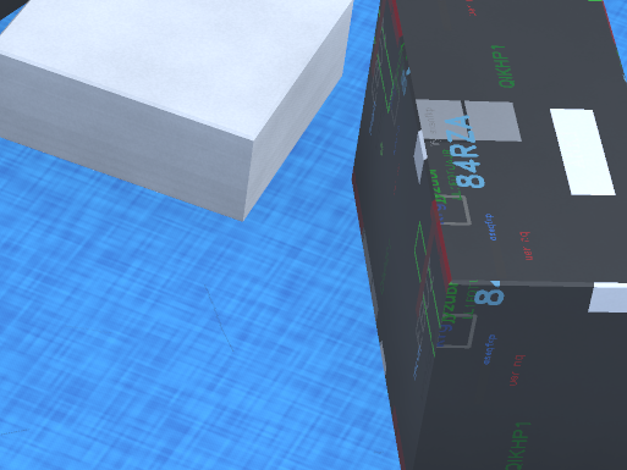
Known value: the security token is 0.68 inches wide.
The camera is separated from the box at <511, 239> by 28.7 inches.
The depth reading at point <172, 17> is 33.8 inches.
